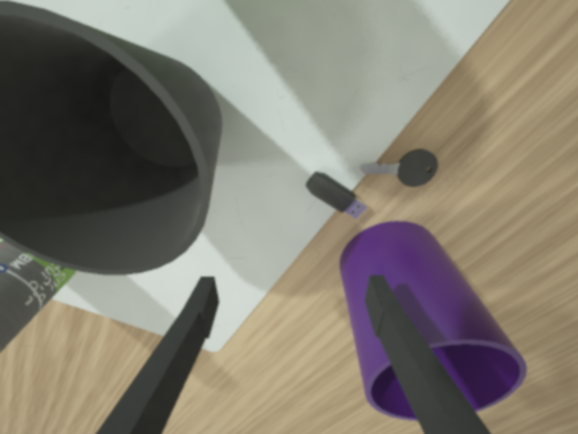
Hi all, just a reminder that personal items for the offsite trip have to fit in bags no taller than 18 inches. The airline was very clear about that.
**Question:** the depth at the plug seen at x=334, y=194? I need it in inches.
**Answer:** ~6.7 inches

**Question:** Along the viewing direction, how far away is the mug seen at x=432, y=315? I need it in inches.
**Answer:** ~5.1 inches

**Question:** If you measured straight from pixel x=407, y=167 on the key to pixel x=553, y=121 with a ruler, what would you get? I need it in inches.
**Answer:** ~3.4 inches

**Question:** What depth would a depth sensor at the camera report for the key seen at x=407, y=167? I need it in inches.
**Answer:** ~6.6 inches

